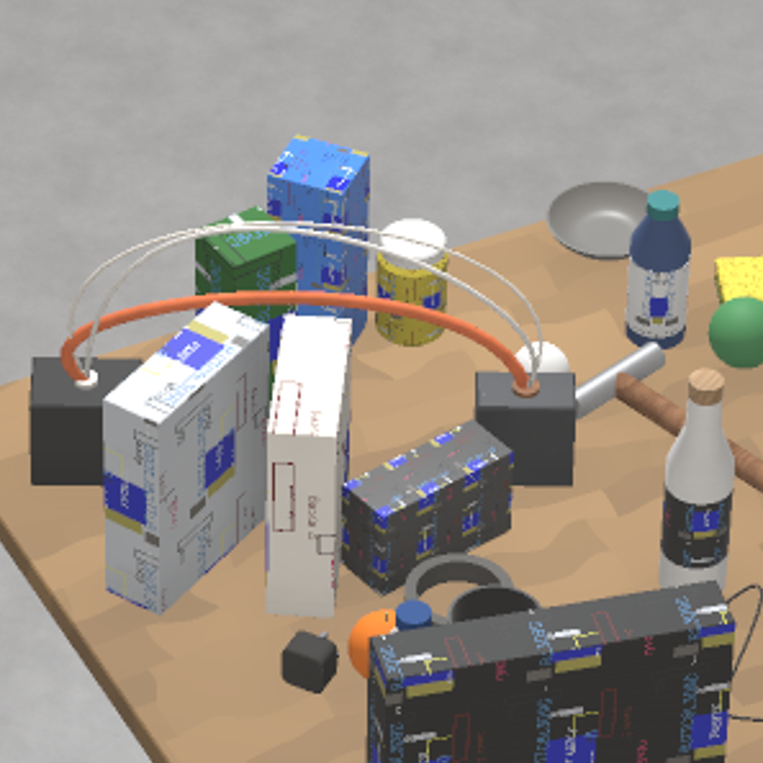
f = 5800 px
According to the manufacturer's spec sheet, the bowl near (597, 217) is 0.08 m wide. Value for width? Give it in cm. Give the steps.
Real size: about 8.0 cm, as given
Answer: 8.0 cm
